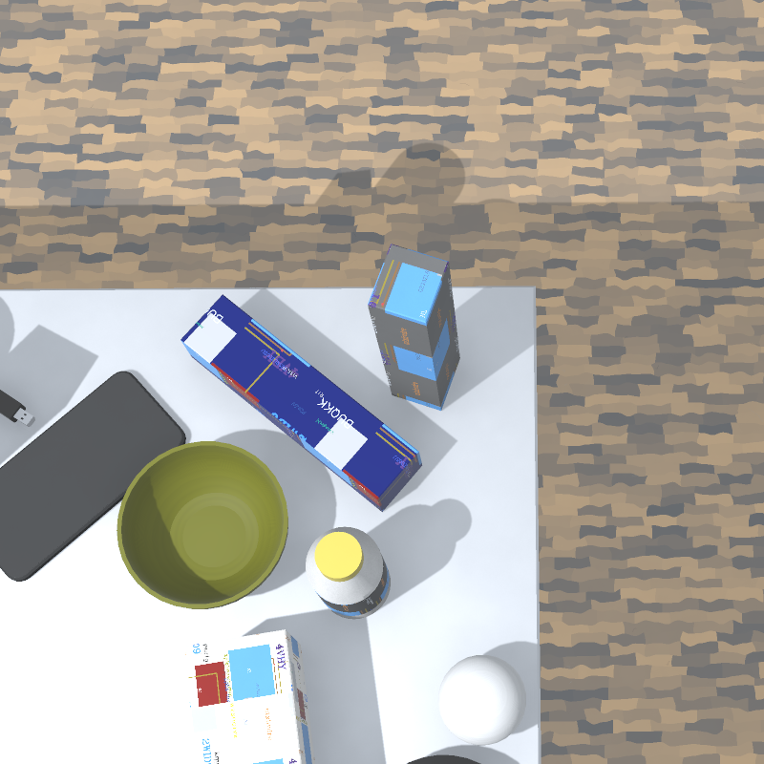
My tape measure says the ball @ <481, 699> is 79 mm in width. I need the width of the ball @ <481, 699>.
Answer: 79 mm
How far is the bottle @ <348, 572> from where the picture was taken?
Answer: 1354 mm
